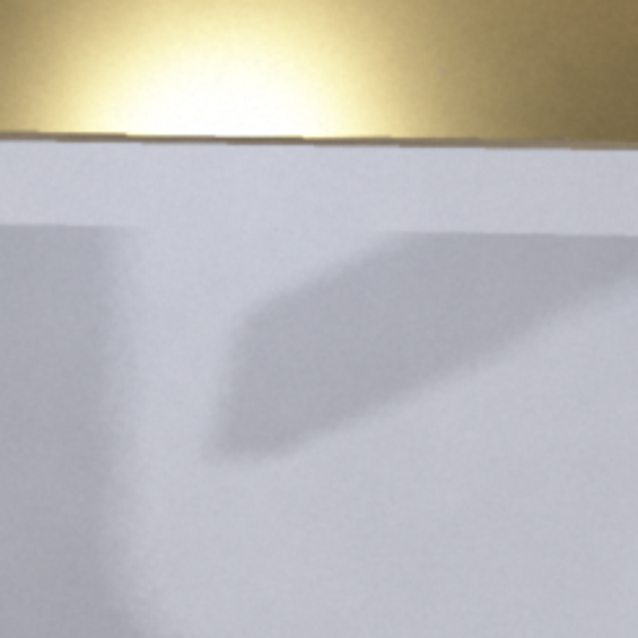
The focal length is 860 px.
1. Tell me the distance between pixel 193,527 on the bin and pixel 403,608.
About 0.037 m.
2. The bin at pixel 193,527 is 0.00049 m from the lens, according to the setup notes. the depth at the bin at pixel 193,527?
0.00049 m can't be right. It looks like about 0.144 m.
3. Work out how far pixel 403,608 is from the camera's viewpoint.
About 0.151 m.
